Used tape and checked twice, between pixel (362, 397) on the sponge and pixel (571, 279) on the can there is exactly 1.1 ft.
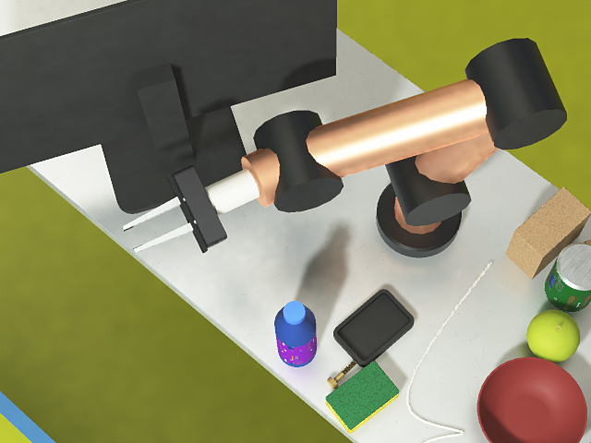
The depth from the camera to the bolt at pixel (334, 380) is 5.5 ft.
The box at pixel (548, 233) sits 5.5 ft from the camera.
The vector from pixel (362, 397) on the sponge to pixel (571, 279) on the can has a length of 1.1 ft.
